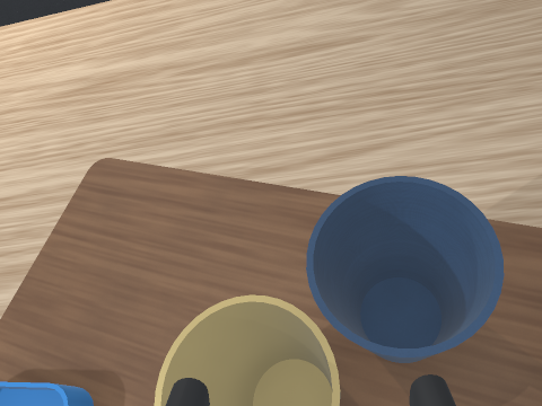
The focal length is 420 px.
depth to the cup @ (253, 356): 9.2 inches
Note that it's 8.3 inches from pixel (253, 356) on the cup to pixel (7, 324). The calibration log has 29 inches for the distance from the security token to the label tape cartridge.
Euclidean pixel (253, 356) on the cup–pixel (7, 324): 8.3 inches
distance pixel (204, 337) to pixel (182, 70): 11.8 inches
